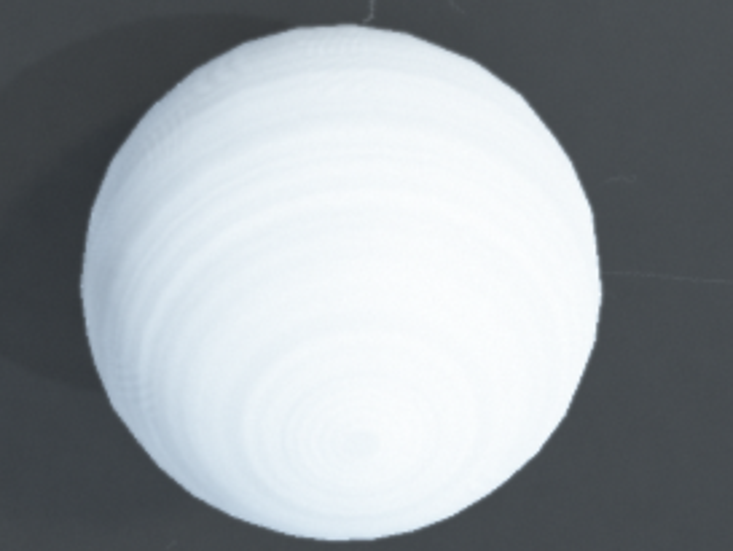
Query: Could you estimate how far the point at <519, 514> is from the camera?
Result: ~0.22 metres.
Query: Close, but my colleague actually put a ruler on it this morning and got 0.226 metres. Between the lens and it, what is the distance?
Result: 0.226 metres.
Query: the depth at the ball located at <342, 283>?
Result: ~0.119 metres.
